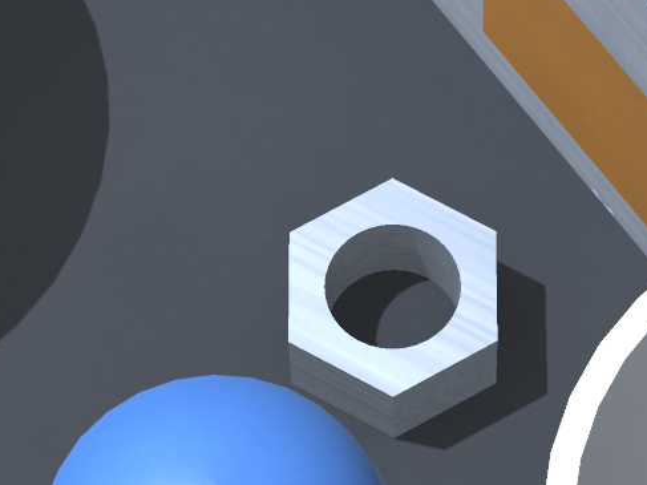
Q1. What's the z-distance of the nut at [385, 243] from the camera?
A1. 528 mm

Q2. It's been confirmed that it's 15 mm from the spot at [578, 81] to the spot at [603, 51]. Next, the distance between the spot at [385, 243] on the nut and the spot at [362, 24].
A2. 36 mm

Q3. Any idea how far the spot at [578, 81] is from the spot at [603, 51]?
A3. 15 mm

